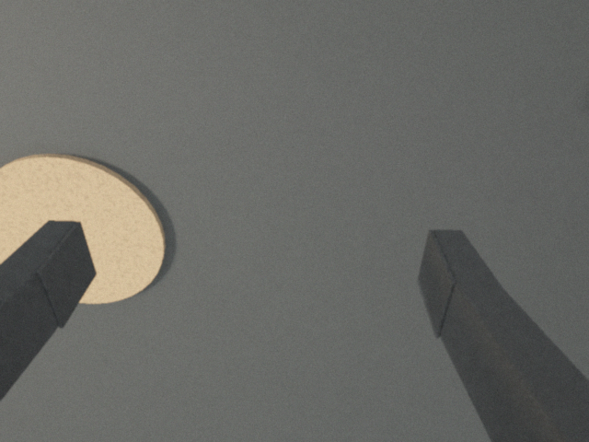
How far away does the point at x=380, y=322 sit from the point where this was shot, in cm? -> It's 27.8 centimeters away.
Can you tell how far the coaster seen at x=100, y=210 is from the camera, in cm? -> Close to 22.1 centimeters.
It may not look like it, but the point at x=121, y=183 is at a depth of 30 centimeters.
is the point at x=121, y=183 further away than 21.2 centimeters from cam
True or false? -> True.
